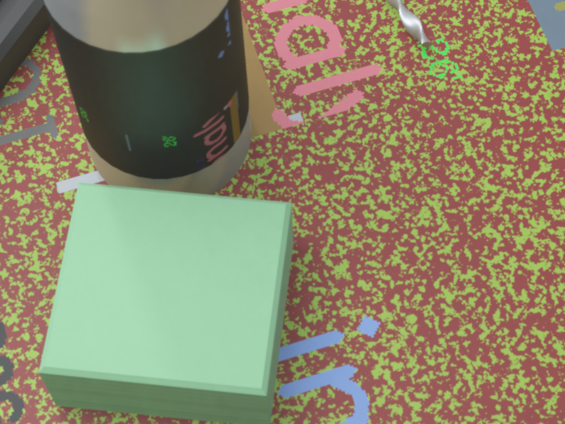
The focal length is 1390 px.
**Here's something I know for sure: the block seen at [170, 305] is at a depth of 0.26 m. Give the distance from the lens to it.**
0.26 m.

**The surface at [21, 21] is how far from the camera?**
0.301 m.

